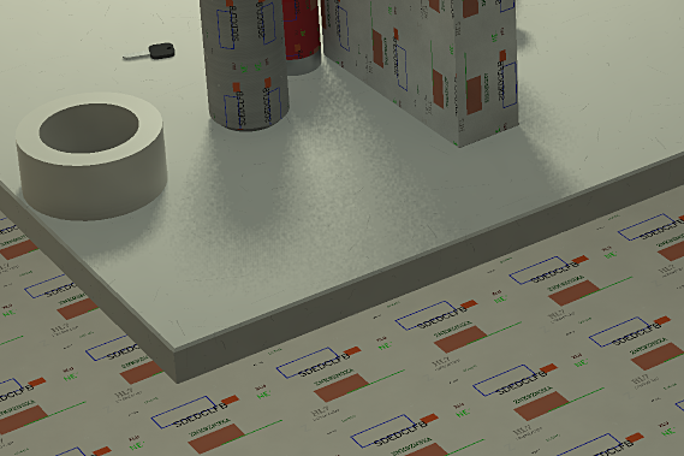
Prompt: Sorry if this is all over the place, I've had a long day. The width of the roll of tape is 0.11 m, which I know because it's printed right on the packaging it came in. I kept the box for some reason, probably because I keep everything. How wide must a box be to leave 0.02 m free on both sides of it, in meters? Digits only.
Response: 0.15

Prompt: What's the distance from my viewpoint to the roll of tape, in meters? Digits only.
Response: 2.09

